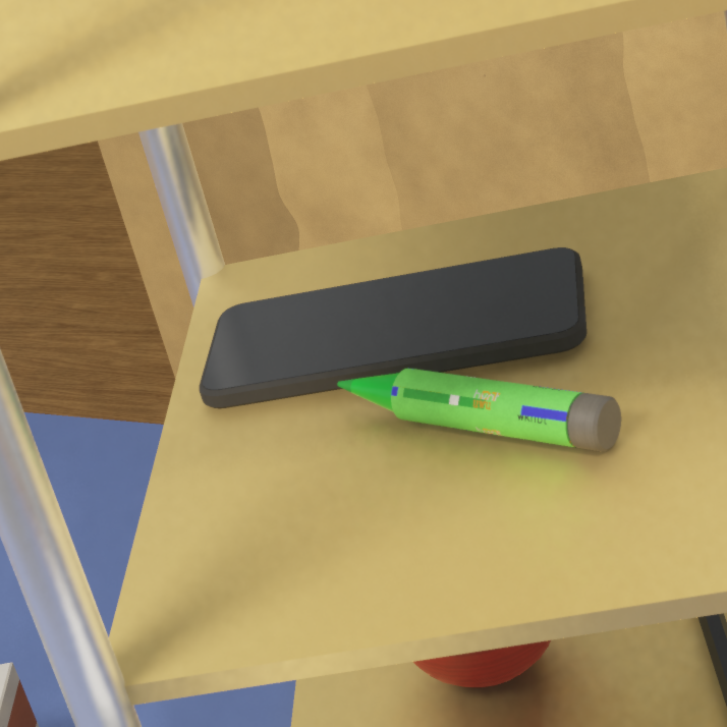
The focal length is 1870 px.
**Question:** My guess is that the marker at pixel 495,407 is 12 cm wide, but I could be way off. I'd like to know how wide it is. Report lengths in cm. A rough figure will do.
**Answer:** 2

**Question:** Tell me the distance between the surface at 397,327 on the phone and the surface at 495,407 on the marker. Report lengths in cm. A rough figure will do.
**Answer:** 9

